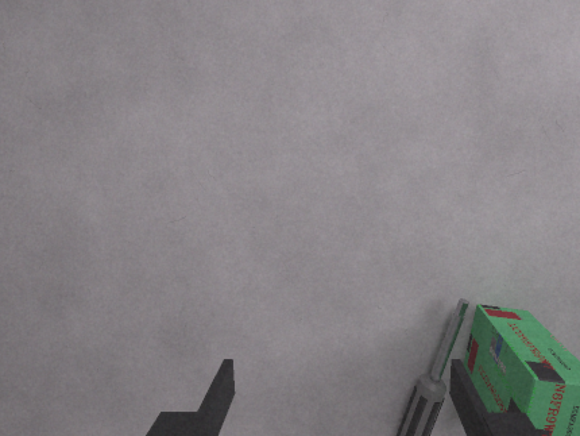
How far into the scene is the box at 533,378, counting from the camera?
Along the camera's viewing axis, the box at 533,378 is 16.6 cm out.
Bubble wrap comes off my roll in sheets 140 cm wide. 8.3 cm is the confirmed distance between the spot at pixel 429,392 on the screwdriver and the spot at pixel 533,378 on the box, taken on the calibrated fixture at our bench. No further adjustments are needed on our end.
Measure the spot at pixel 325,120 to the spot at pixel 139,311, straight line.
Measured point to point, the spot at pixel 325,120 and the spot at pixel 139,311 are 17.7 cm apart.
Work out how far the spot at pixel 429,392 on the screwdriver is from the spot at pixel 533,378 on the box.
The straight-line distance between the spot at pixel 429,392 on the screwdriver and the spot at pixel 533,378 on the box is 8.3 cm.
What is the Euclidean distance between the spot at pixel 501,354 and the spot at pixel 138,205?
Measured in 3D, the distance from the spot at pixel 501,354 to the spot at pixel 138,205 is 23.3 cm.
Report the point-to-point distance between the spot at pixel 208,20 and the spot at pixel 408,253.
The Euclidean distance from the spot at pixel 208,20 to the spot at pixel 408,253 measures 18.4 cm.
